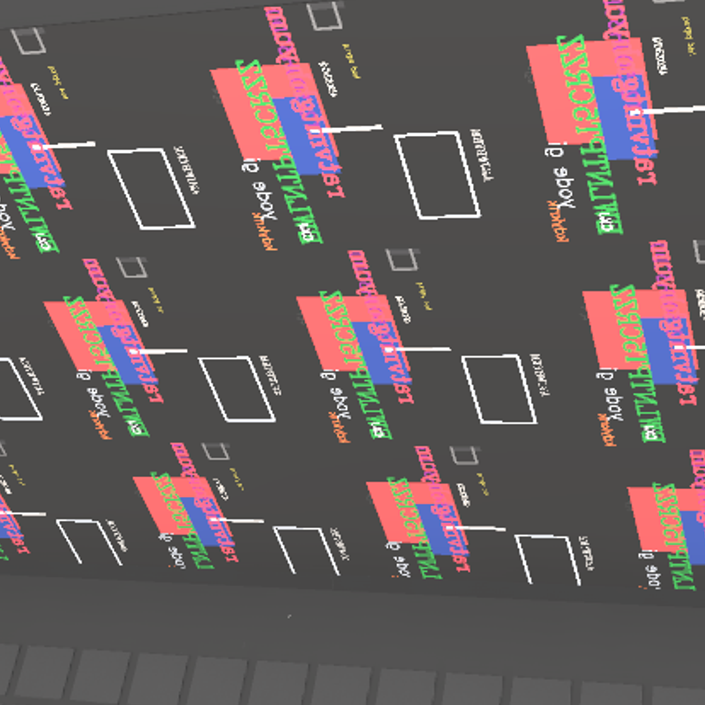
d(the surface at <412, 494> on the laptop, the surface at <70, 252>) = 11.5 cm
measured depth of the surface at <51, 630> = 53.1 cm
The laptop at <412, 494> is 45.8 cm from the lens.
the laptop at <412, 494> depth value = 45.8 cm
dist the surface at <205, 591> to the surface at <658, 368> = 17.3 cm
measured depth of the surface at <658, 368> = 40.1 cm
